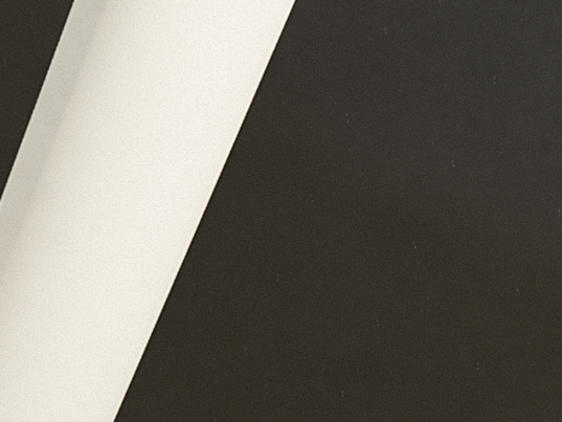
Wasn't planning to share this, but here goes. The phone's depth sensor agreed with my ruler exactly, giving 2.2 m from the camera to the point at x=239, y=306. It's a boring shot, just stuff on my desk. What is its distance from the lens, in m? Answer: According to the information above, 2.2 m.
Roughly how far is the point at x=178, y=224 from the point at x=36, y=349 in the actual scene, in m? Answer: Straight line: 0.116 m.
